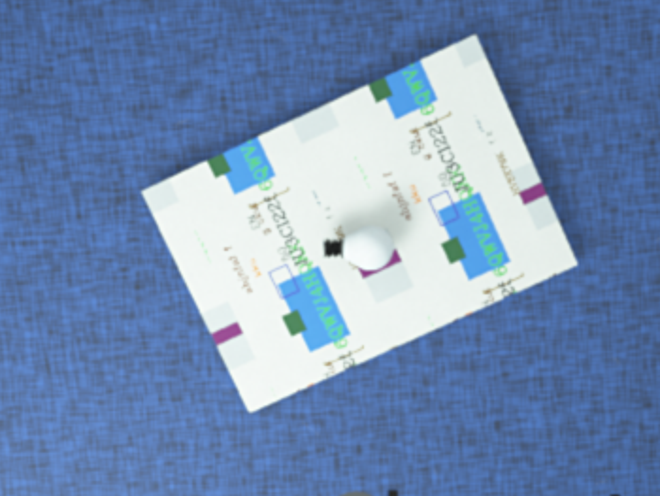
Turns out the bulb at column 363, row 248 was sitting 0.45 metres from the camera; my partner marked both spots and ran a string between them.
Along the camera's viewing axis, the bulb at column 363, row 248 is 0.45 metres out.
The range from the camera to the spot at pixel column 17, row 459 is 0.514 metres.
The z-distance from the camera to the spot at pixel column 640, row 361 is 0.485 metres.
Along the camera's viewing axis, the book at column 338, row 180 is 0.471 metres out.
